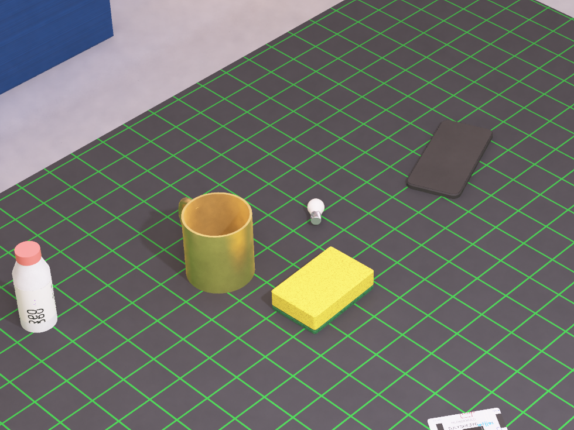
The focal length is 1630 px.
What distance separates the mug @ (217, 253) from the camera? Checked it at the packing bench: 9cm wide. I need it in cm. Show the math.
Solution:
Physical size = 9.0 cm (as stated)
Edges: (184, 247), (253, 238)
Size in pixels = √((253 - 184)² + (247 - 238)²) = 70 px
Distance = focal length × physical size / size in pixels = 1630 × 9.0 / 70 = 209.6 cm
